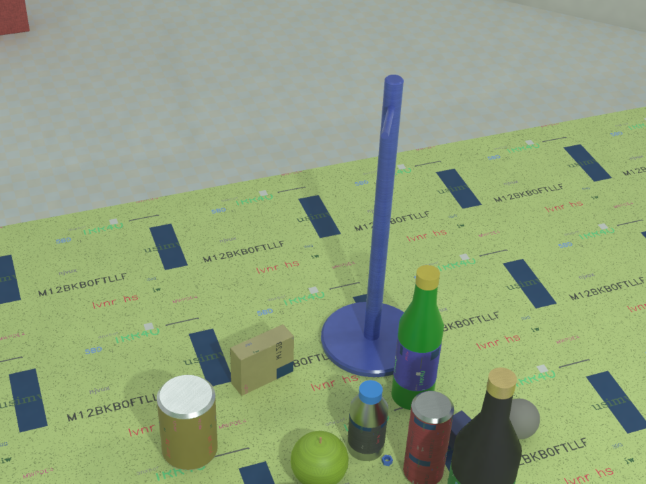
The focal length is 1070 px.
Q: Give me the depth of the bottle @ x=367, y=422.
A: Looks like 1.37 m.
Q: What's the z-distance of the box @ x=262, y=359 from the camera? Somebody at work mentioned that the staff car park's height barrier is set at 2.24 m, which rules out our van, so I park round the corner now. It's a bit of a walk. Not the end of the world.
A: 1.48 m, roughly.
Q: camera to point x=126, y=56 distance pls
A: Roughly 4.01 m.
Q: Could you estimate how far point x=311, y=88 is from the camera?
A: 3.89 m, roughly.
